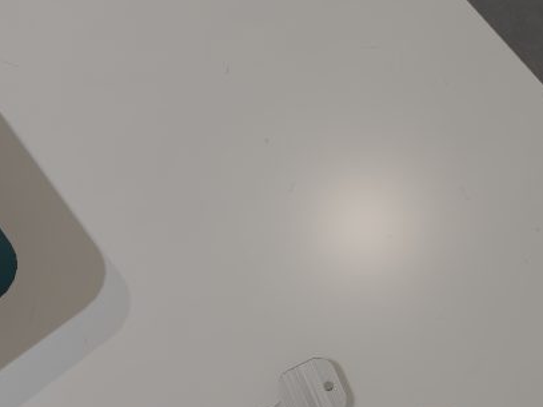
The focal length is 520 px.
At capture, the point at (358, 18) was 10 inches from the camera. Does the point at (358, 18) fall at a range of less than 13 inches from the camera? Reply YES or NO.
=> YES
